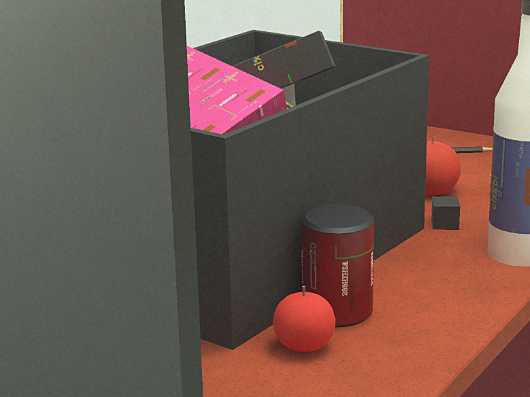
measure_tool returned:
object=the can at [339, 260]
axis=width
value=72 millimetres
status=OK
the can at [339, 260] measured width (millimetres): 72
